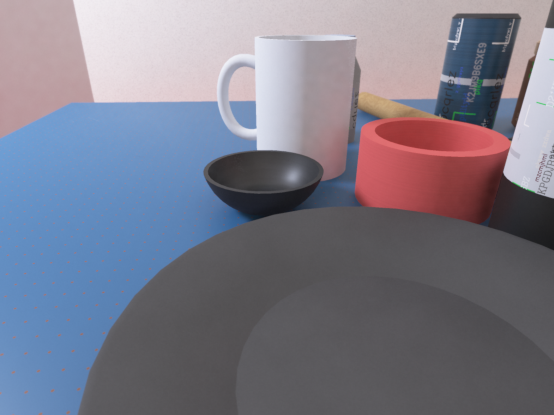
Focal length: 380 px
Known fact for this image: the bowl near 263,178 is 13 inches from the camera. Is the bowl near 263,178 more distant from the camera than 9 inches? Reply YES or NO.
YES
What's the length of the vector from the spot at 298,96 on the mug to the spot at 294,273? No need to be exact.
It comes to 6 inches.
